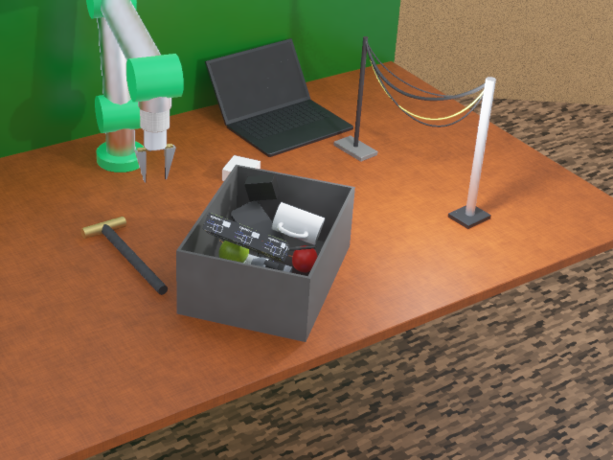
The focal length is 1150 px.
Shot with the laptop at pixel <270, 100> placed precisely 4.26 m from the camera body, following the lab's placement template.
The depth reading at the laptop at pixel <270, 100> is 4.26 m.
